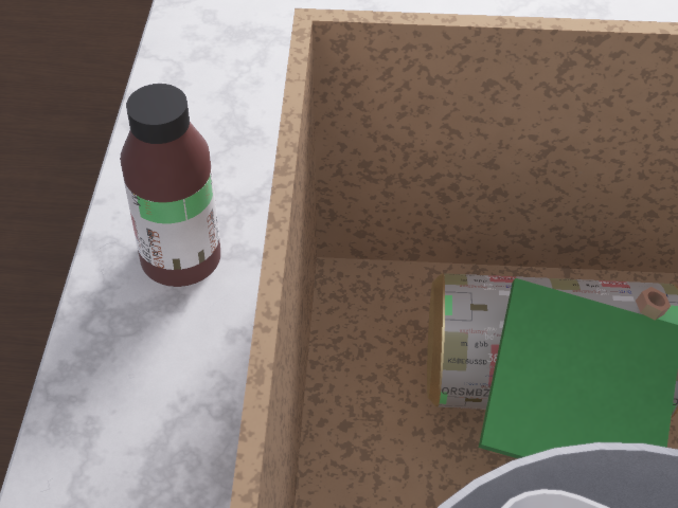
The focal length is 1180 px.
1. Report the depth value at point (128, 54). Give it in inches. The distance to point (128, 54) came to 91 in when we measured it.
91 in
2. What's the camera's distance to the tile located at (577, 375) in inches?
~25.2 in
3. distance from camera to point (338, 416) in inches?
~28.4 in
